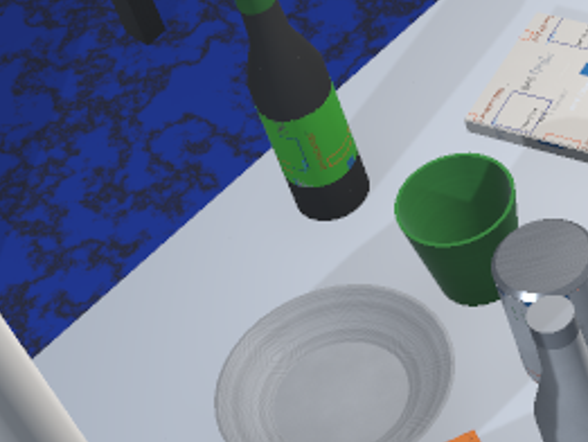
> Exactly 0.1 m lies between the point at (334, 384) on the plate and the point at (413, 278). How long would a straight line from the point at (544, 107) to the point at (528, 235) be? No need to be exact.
0.2 m
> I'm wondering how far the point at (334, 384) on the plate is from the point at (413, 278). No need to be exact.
0.1 m
